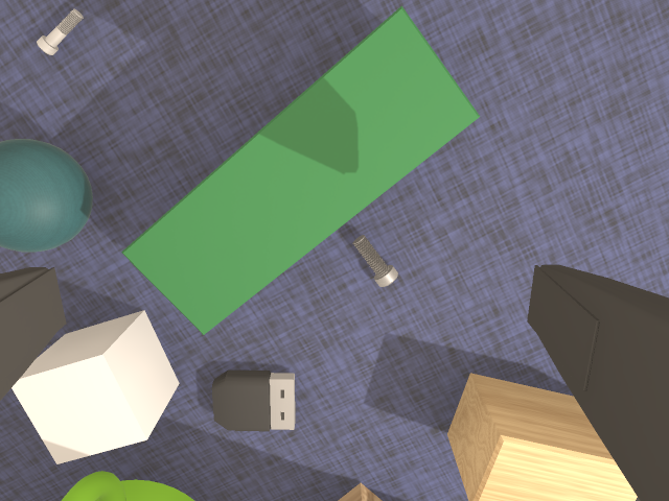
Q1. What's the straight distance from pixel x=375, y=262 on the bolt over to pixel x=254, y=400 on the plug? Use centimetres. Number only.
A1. 8

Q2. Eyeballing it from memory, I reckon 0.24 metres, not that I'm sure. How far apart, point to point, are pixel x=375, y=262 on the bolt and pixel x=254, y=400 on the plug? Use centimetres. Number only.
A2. 8

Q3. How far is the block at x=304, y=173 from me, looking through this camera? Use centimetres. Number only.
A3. 14.6

